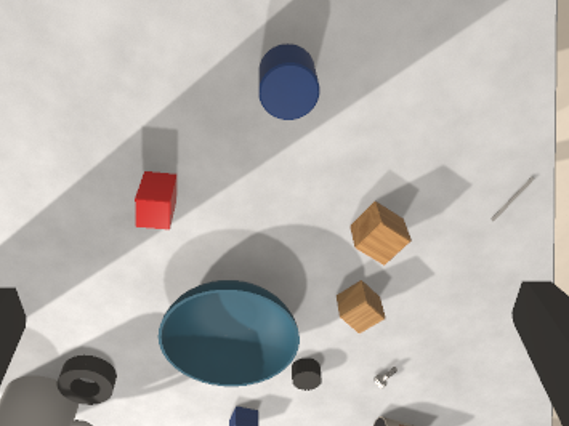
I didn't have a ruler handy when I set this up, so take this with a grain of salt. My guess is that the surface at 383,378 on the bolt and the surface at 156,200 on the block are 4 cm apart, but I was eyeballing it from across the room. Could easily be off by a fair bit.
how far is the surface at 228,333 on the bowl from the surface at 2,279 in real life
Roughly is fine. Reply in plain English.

A straight line from the surface at 228,333 on the bowl to the surface at 2,279 would be 22 cm long.

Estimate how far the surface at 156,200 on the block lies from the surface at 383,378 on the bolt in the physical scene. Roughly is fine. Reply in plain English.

A straight line from the surface at 383,378 on the bolt to the surface at 156,200 on the block would be 33 cm long.

